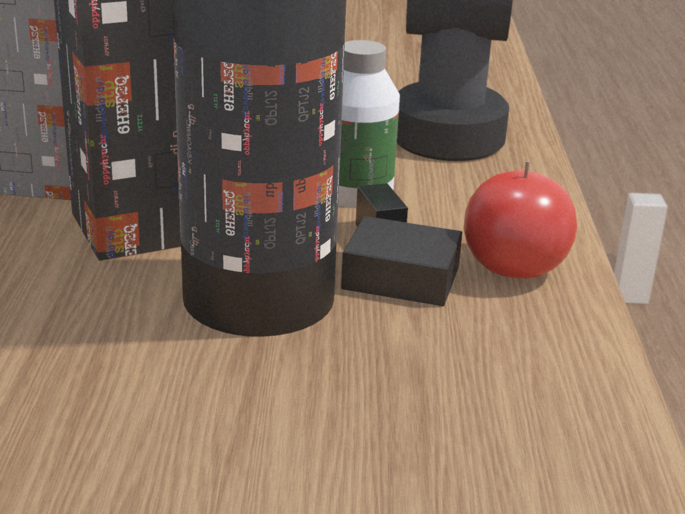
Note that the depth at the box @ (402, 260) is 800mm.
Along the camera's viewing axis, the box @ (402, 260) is 800mm out.
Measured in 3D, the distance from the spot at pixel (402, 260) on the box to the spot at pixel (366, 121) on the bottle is 158mm.
